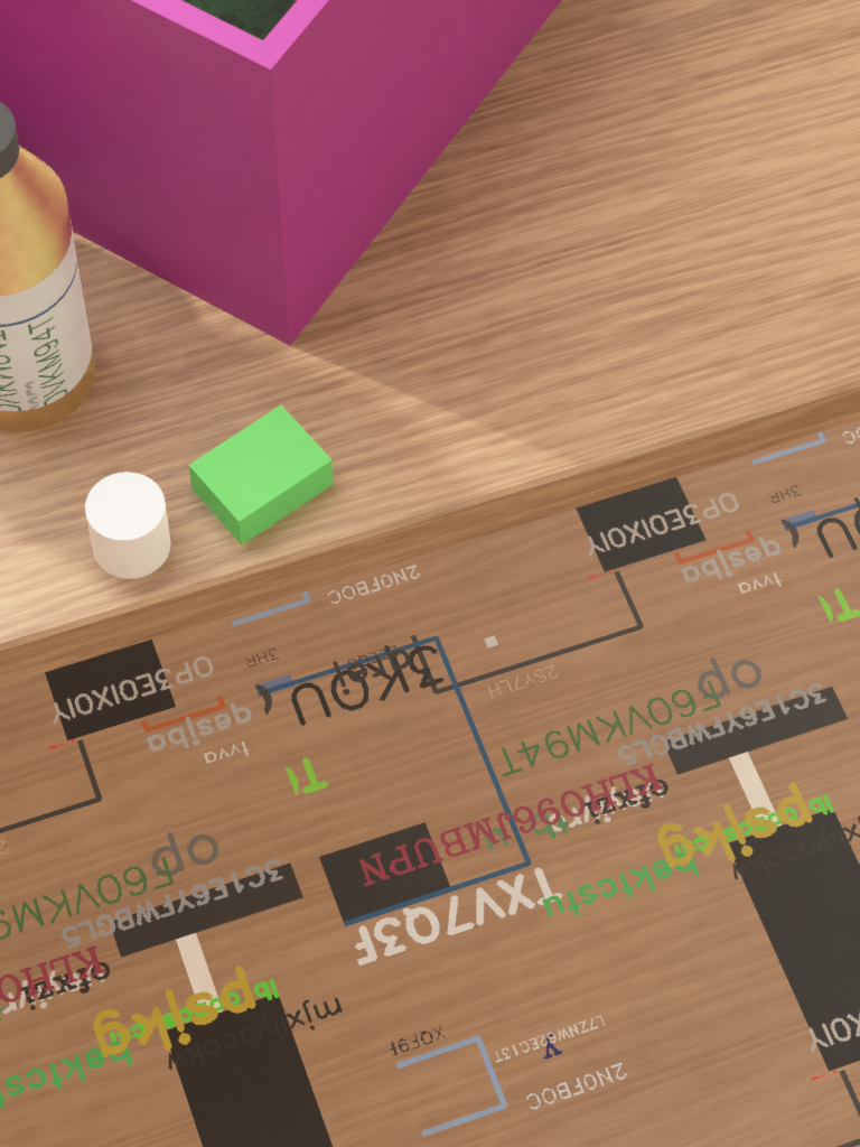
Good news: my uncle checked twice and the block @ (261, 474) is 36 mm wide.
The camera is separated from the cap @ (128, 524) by 843 mm.
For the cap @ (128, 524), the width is 22 mm.
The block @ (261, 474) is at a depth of 862 mm.
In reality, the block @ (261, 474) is 36 mm wide.
